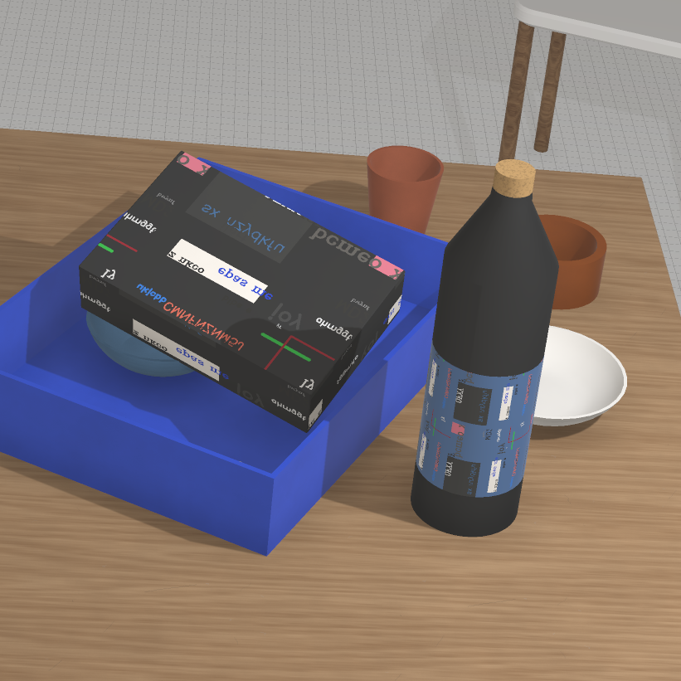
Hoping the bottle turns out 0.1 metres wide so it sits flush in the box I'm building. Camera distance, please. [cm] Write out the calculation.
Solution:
Actual size ≈ 8.6 cm
Edges: (432, 339), (543, 355)
Size in pixels = √((543 − 432)² + (355 − 339)²) = 112 px
Focal length ≈ 2230 px
Distance from the camera = focal length × actual size ÷ size in pixels = 2230 × 8.6 ÷ 112 = 171.2 cm
